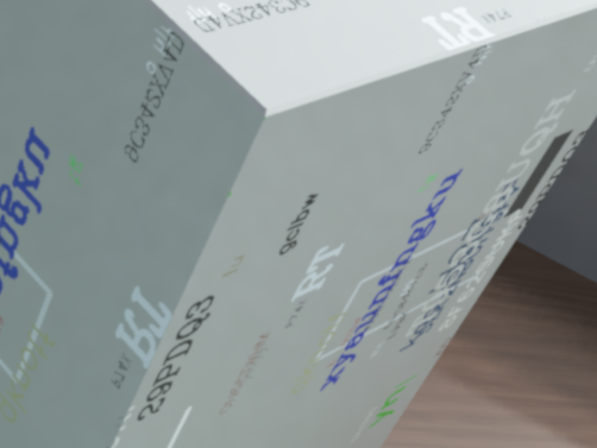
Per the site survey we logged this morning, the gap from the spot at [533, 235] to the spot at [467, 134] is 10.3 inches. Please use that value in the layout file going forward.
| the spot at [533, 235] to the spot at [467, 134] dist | 10.3 inches |
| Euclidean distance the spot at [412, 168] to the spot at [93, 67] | 2.5 inches |
